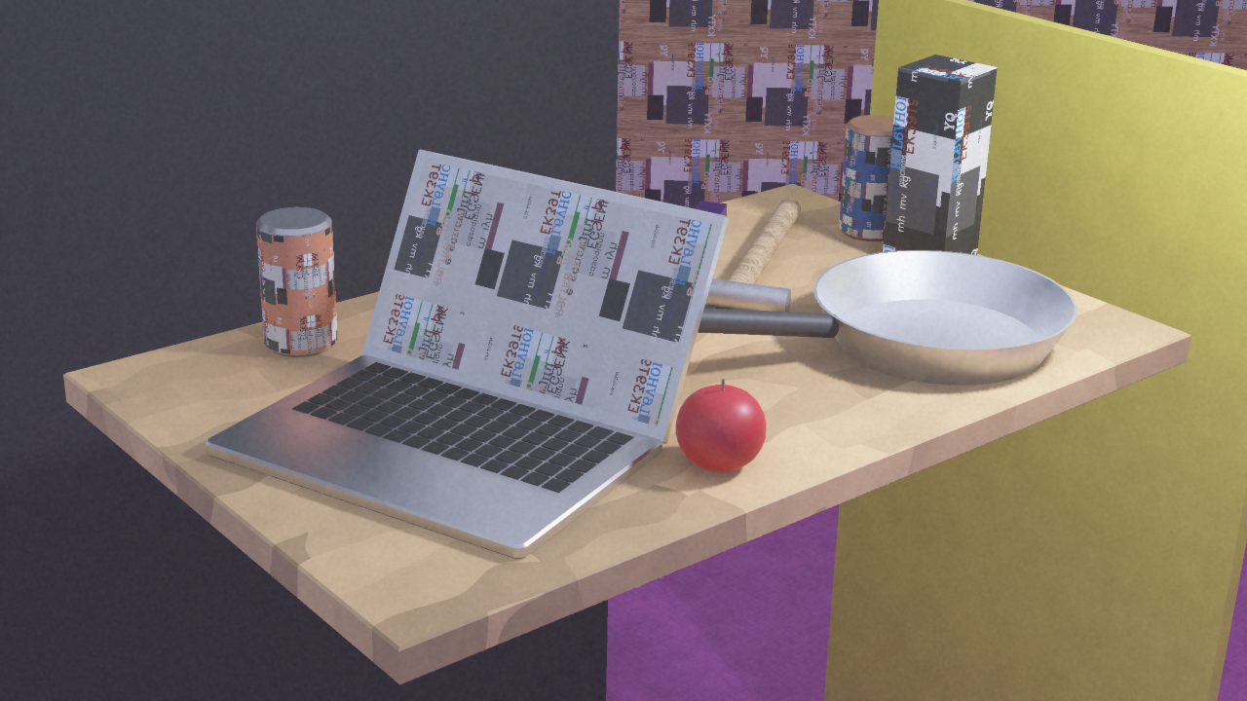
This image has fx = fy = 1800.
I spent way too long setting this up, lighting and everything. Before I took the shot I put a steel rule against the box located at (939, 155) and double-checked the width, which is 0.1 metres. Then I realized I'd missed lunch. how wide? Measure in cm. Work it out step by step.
Physical size ≈ 10.0 cm (from the question)
So the width is 10.0 cm.
